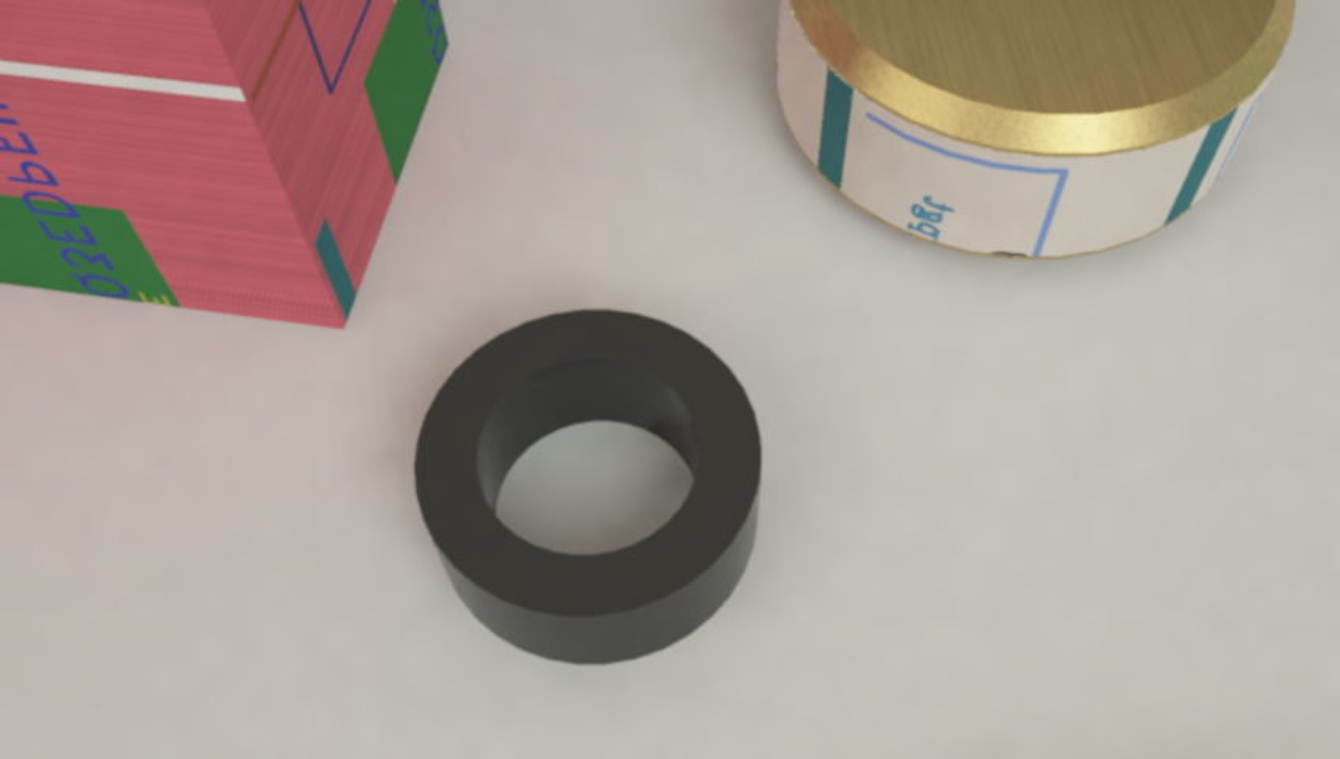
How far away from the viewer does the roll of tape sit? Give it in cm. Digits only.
20.3
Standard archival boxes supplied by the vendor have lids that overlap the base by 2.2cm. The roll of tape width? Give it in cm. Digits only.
4.9
